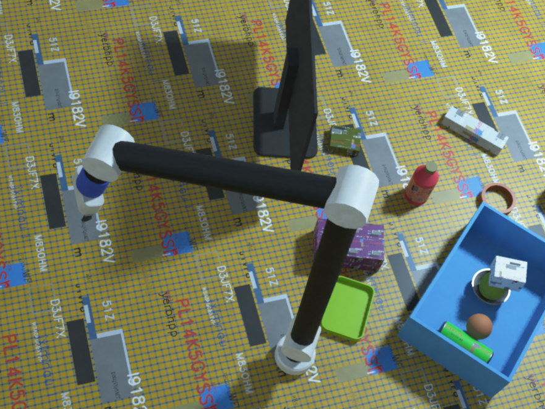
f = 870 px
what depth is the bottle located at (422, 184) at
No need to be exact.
2.2m
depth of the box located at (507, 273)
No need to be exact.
2m
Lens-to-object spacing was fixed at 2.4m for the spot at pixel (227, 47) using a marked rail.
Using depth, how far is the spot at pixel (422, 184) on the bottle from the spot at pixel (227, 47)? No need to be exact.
0.7m
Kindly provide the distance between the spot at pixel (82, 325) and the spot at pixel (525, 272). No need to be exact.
1m
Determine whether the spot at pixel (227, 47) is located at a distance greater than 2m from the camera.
yes
